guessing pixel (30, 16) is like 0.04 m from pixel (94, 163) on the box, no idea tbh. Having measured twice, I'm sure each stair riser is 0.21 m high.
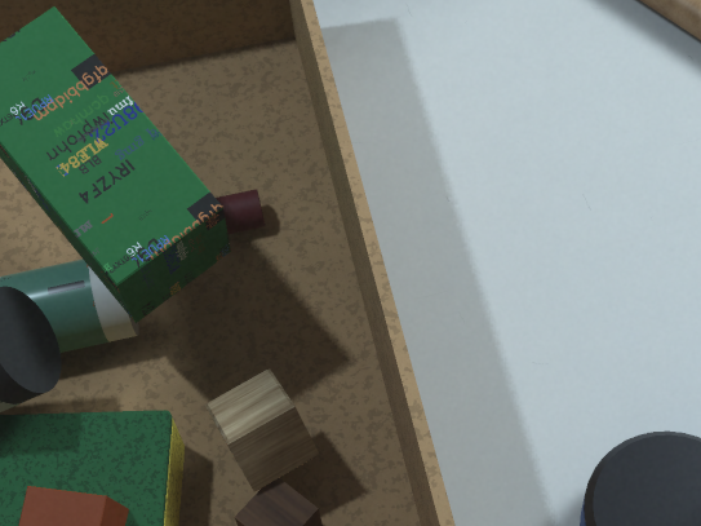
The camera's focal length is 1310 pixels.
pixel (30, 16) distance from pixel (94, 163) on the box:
0.19 m
